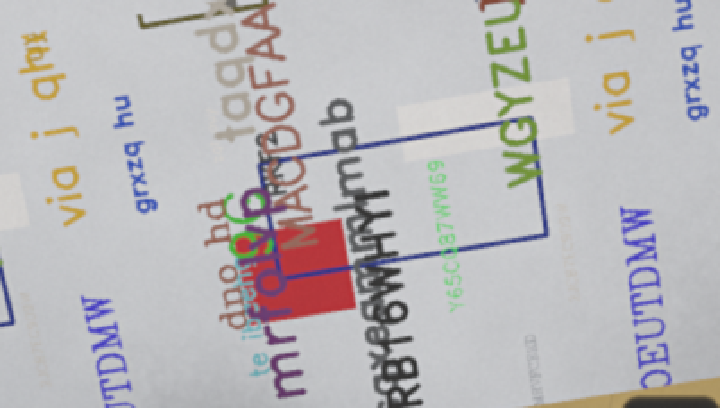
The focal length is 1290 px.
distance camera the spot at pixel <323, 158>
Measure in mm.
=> 207
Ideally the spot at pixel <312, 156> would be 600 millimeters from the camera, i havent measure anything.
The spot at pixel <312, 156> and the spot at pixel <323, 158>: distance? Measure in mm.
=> 2
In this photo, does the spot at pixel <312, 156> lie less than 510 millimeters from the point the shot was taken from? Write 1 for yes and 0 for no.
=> 1
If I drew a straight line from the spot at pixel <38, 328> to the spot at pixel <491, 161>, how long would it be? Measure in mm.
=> 80
